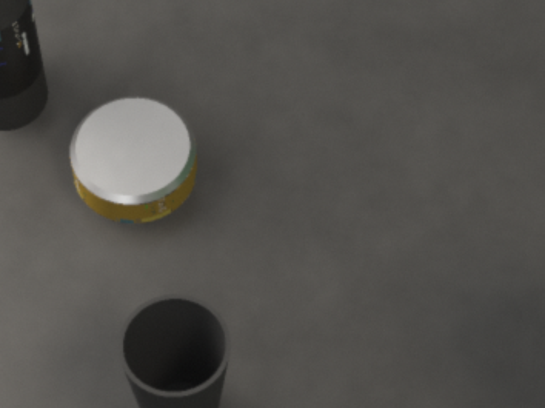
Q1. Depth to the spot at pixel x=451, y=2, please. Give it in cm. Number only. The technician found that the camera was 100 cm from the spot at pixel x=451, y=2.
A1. 100

